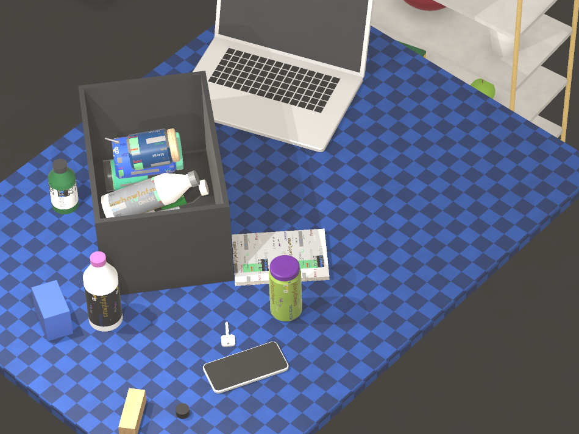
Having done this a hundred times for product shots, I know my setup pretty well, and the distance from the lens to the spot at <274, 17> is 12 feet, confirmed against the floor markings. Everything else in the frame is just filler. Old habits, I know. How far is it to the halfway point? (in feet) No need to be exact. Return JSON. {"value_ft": 6}
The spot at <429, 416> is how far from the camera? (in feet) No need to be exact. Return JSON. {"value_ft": 13}
